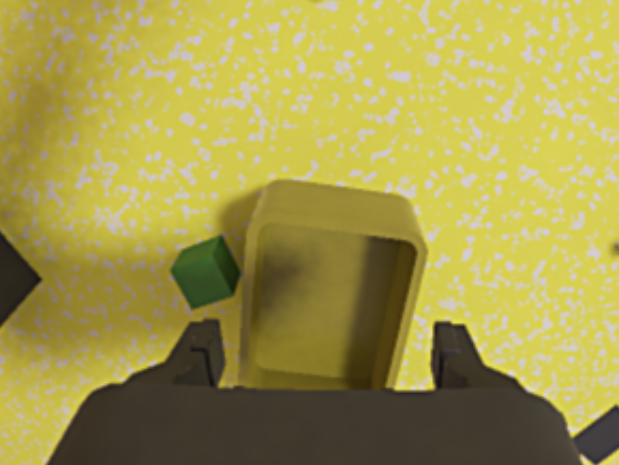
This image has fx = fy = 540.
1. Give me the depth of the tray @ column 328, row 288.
Roughly 0.283 m.
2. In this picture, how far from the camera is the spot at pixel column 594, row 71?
Approximately 0.231 m.
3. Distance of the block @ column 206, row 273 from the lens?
Approximately 0.259 m.
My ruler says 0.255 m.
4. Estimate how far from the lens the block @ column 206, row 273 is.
0.255 m, as you mentioned.
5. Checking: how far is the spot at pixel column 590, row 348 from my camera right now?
Depth: 0.292 m.
